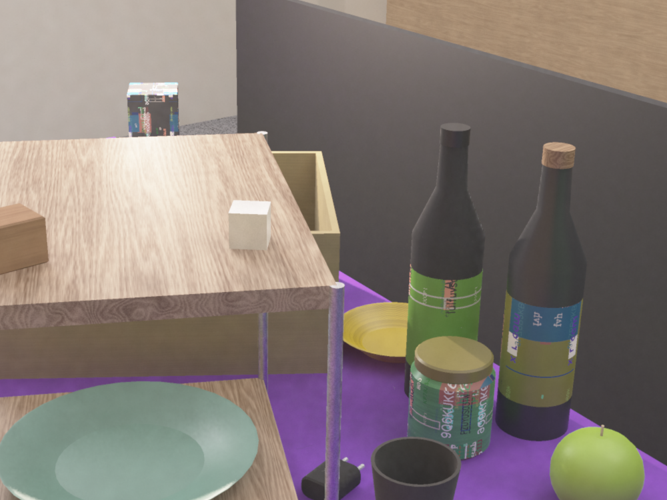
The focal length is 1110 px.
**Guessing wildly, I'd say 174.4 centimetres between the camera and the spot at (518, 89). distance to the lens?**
The depth at the spot at (518, 89) is 155.8 centimetres.

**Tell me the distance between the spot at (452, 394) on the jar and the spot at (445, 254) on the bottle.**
The distance from the spot at (452, 394) on the jar to the spot at (445, 254) on the bottle is 14.8 centimetres.

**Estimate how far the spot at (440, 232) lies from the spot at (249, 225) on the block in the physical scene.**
Going straight from the spot at (249, 225) on the block to the spot at (440, 232) covers 35.4 centimetres.

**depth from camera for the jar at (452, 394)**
The camera is separated from the jar at (452, 394) by 105.8 centimetres.

